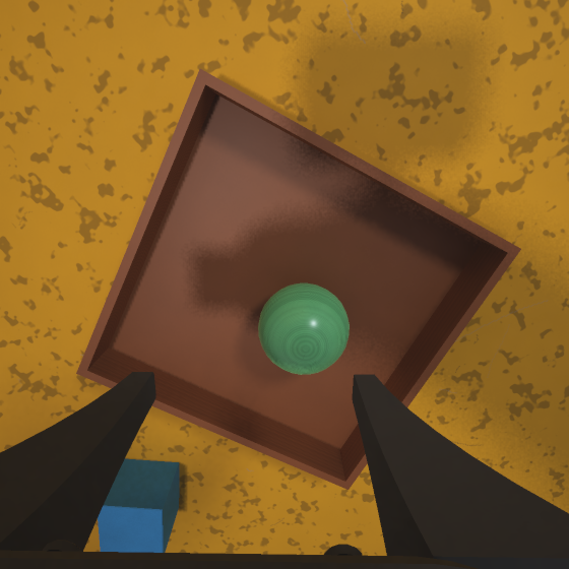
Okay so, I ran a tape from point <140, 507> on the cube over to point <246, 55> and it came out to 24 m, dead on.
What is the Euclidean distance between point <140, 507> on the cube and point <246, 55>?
Roughly 23.5 centimetres. The 24 m figure must have the wrong number or unit.

